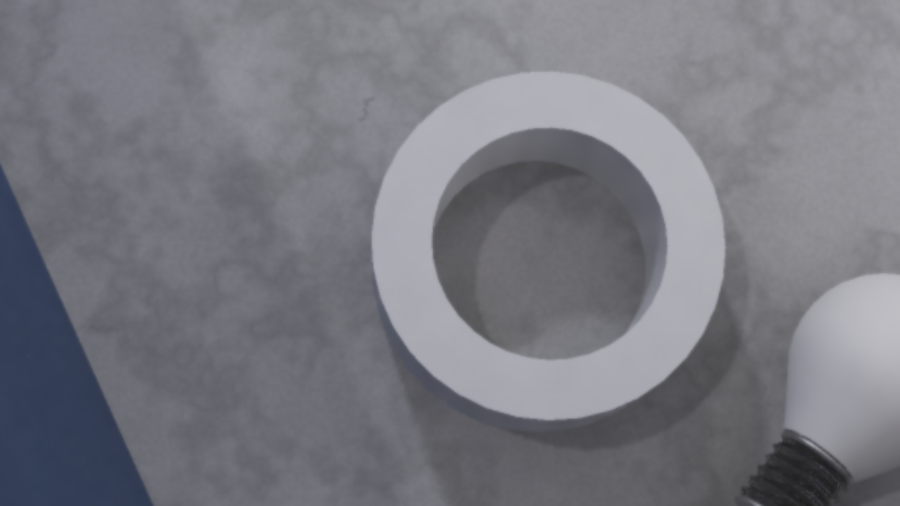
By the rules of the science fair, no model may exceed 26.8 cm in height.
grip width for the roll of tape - 4.8 cm.
